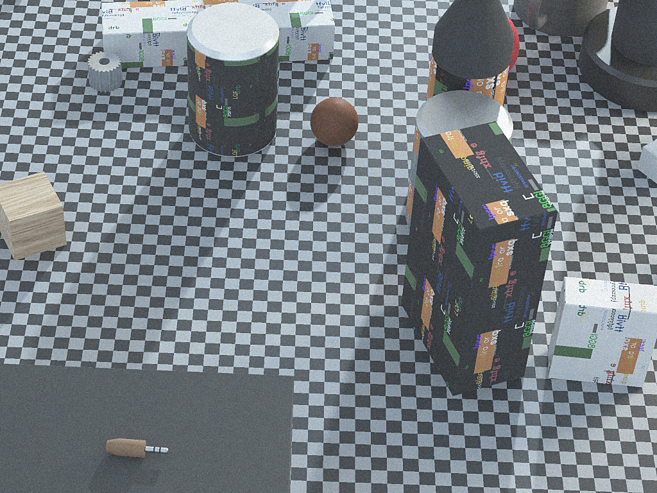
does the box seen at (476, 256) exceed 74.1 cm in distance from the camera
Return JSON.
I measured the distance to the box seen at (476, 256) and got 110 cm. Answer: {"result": true}
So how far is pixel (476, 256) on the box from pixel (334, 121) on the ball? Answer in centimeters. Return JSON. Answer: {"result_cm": 30.9}
